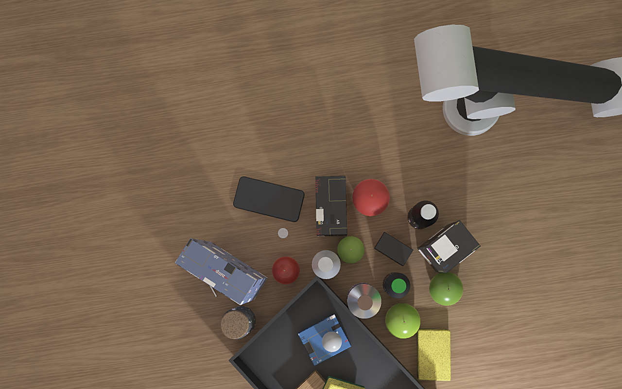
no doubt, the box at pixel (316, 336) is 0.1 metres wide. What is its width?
0.1 metres wide.

